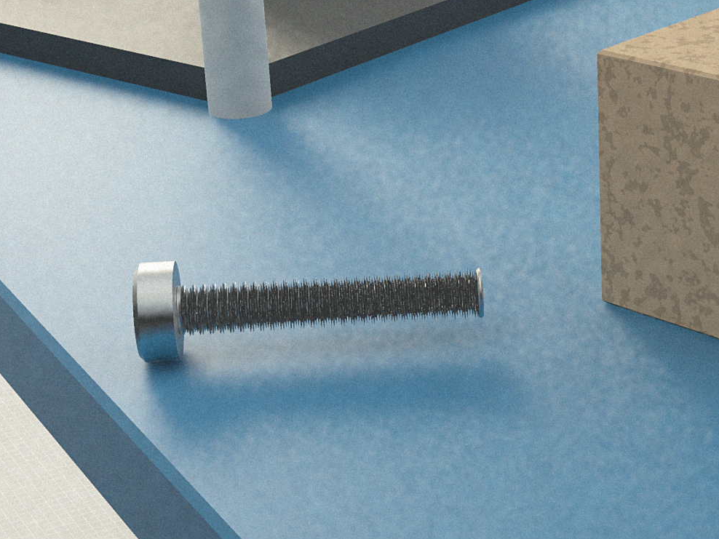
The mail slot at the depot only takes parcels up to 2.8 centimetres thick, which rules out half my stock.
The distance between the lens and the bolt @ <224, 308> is 48 centimetres.
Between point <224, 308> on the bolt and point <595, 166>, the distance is 15.2 centimetres.
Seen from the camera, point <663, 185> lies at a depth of 47.6 centimetres.
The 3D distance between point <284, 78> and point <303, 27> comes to 3.6 centimetres.
